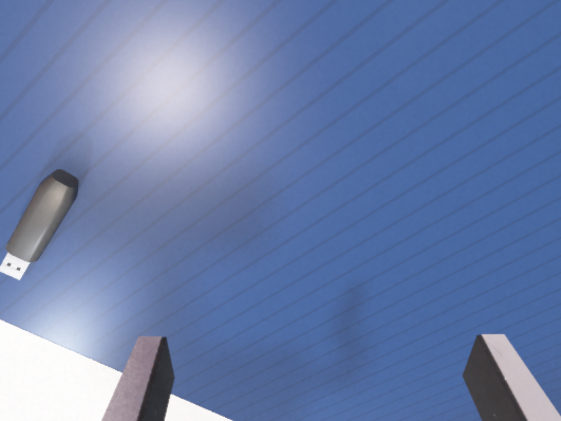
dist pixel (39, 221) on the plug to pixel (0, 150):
2.6 cm
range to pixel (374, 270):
17.6 cm
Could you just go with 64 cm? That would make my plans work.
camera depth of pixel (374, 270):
17.6 cm
